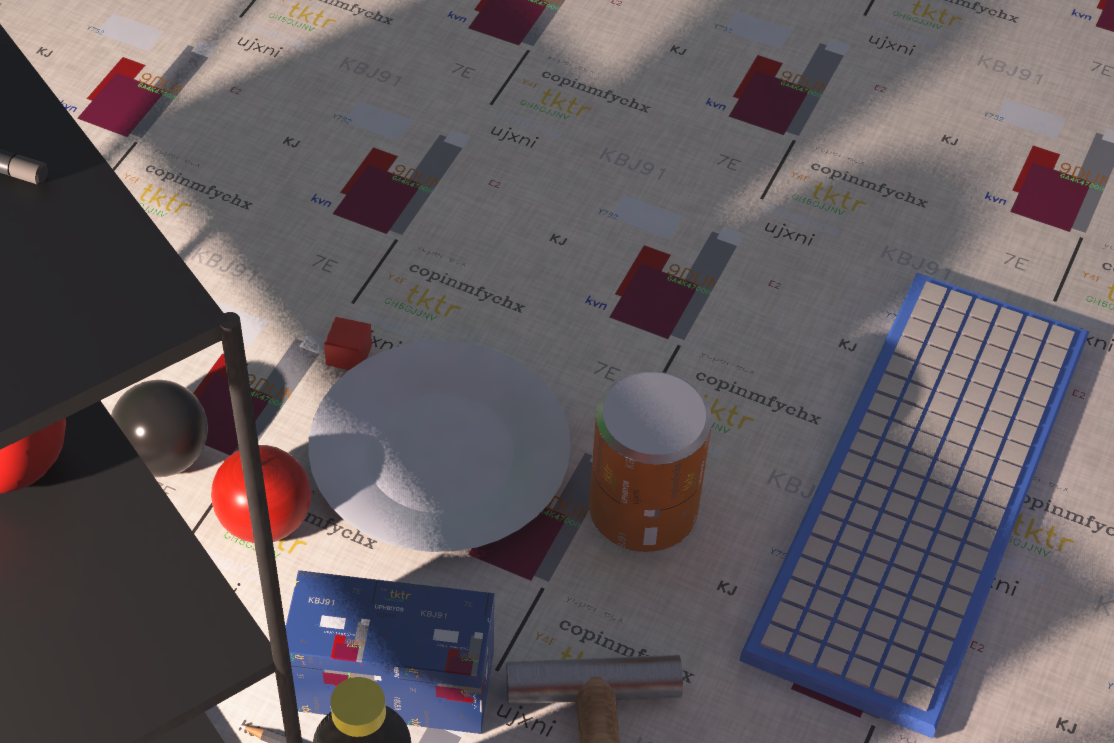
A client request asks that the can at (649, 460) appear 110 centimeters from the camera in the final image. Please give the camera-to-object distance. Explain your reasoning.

Real size ≈ 12.4 cm
Edge pixels: (640, 551), (658, 372)
Size in the image = √((658 − 640)² + (551 − 372)²) = 180 px
Focal length ≈ 2030 px
Depth = focal length × real size ÷ size in the image = 2030 × 12.4 ÷ 180 = 139.8 cm
